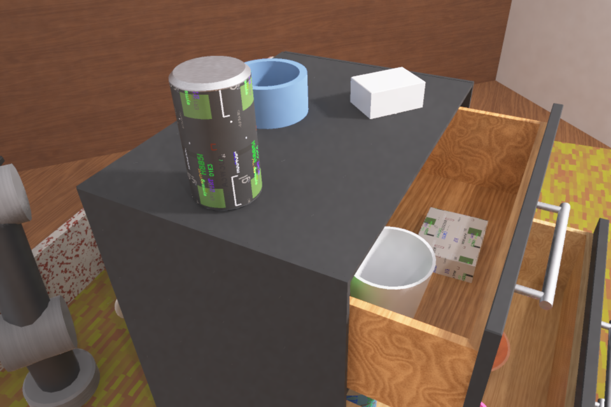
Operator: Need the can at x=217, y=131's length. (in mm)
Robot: 132
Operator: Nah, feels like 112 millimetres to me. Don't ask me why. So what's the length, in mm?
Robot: 132
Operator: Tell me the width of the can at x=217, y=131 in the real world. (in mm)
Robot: 64
